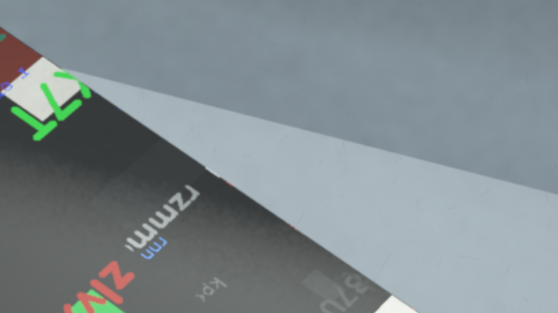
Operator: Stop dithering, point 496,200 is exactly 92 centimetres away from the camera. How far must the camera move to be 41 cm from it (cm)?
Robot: 51 cm
